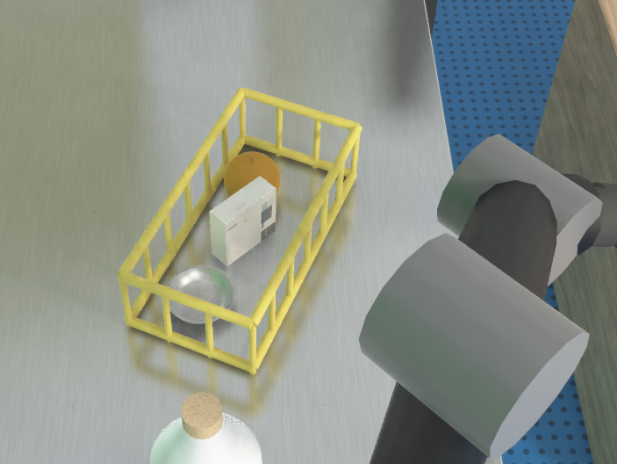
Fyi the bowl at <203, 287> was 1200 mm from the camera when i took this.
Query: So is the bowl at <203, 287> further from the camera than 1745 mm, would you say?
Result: Nope.
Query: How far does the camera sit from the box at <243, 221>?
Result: Approx. 1189 mm.
